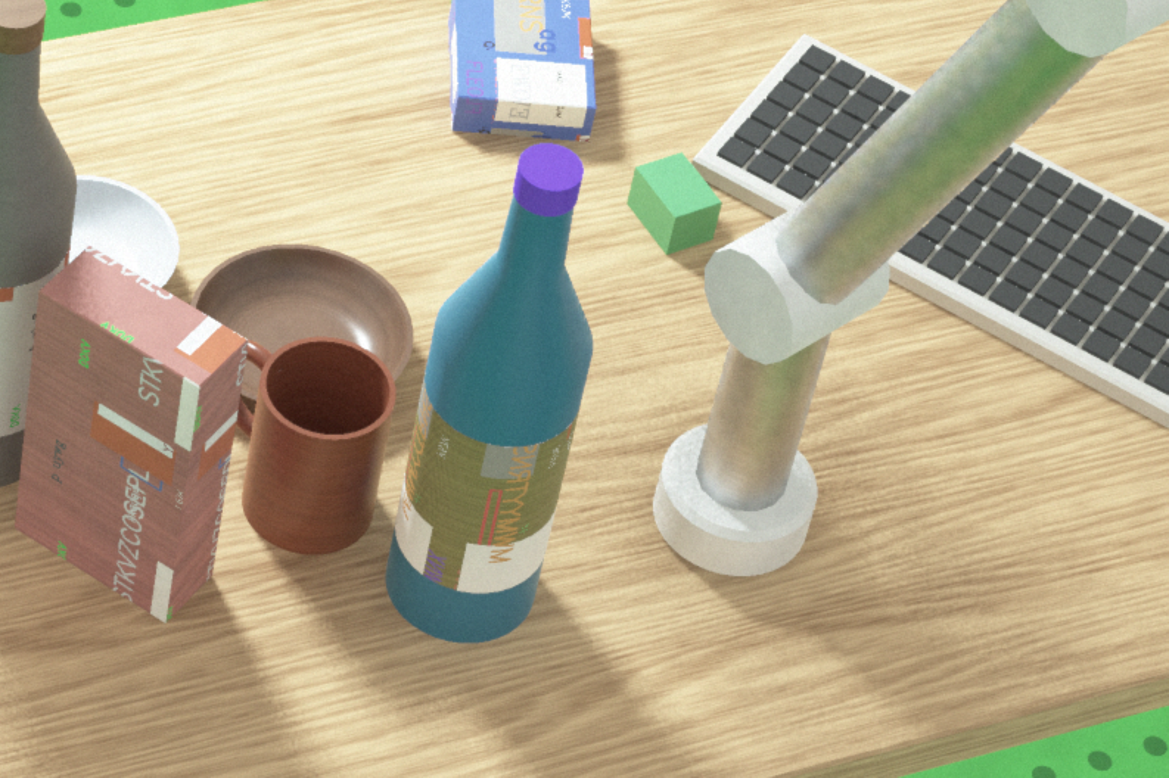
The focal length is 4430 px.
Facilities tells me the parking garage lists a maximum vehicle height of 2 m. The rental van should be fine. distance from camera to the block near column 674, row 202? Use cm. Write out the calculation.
Real span: about 4.1 cm
Endpoints: (644, 226), (703, 180)
Apparent span = sqrt((703 - 644)^2 + (226 - 180)^2) = 75 px
Depth = focal length * real span / apparent span = 4430 * 4.1 / 75 = 242.2 cm
